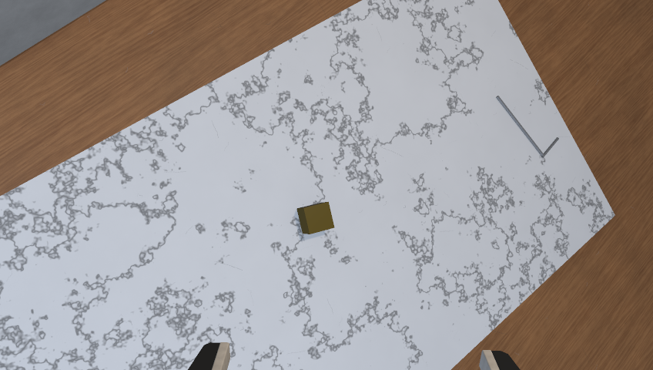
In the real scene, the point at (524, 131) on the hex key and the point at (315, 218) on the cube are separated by 25.7 cm, point to point.
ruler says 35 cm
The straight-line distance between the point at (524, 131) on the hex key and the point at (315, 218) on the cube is 35 cm.
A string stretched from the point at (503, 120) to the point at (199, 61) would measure 42.5 cm.
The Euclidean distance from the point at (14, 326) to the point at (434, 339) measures 47.5 cm.
